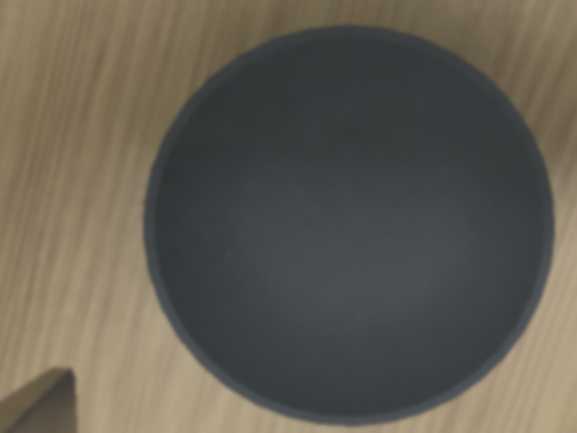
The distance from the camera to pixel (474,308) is 0.278 m.
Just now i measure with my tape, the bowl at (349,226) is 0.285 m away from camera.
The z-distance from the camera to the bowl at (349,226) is 0.285 m.
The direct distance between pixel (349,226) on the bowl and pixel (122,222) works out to 0.066 m.
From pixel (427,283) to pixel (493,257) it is 0.022 m.
